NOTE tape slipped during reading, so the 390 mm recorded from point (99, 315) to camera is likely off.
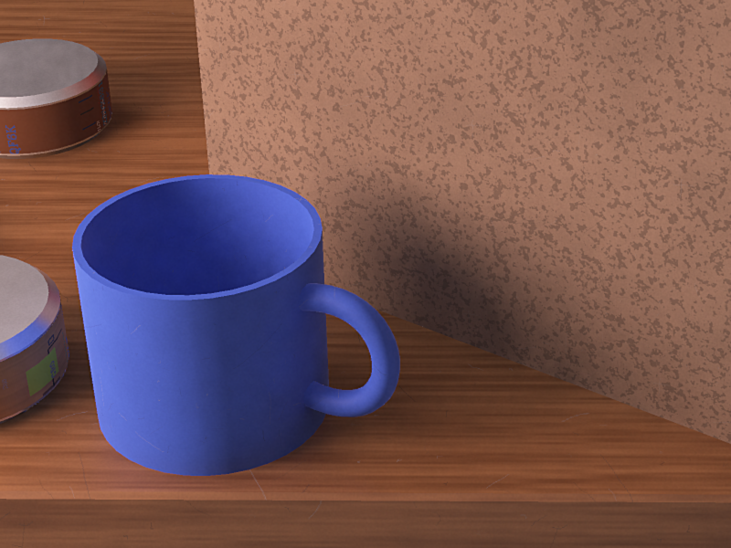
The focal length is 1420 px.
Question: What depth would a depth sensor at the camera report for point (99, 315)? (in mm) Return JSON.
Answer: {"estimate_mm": 496}

